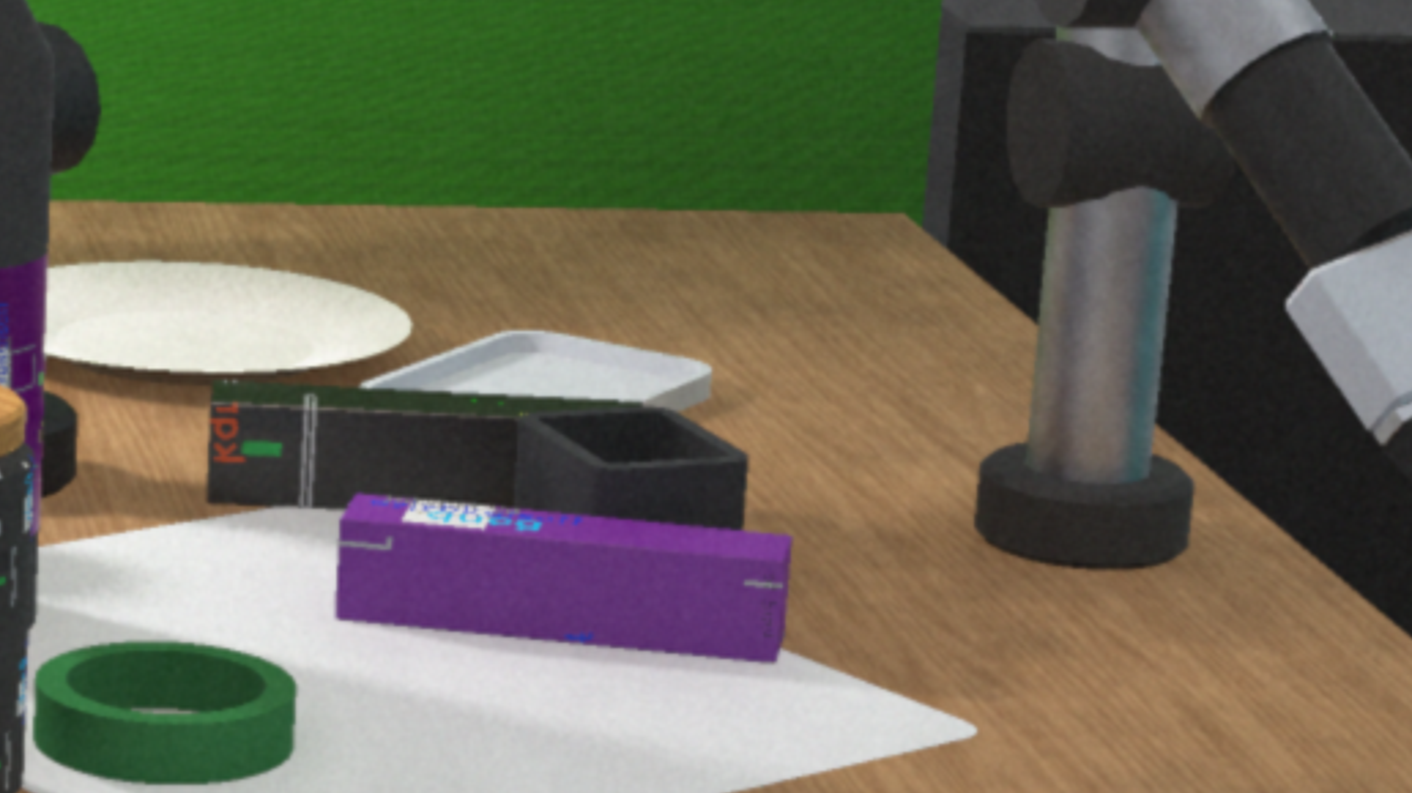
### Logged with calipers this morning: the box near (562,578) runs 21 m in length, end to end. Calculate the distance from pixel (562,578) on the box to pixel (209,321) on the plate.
0.53 m

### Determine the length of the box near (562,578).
It looks closer to 0.18 m, so I'd double-check that 21 m.

